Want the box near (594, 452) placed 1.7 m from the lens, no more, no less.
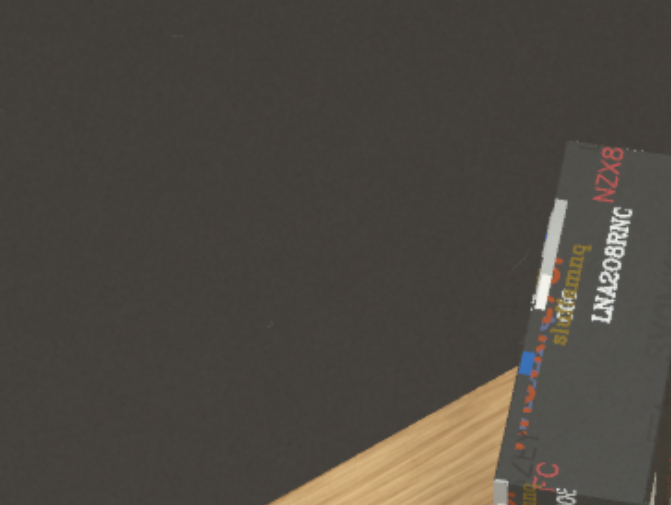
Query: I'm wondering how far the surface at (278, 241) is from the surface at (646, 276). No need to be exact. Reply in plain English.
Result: Measured in 3D, the distance from the surface at (646, 276) to the surface at (278, 241) is 1.1 m.
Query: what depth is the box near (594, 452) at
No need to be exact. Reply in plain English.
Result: Measured from the camera, the box near (594, 452) is 1.5 m away.
